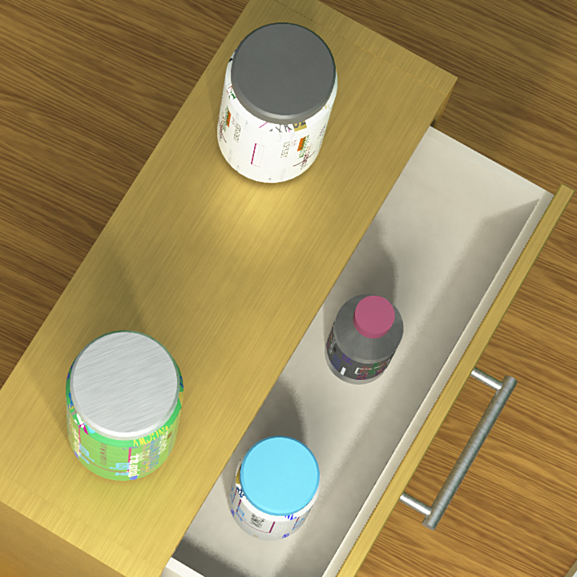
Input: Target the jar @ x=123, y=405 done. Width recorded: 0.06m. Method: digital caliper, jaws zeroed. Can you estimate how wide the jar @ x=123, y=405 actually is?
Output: 0.06m
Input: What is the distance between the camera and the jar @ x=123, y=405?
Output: 1.09m
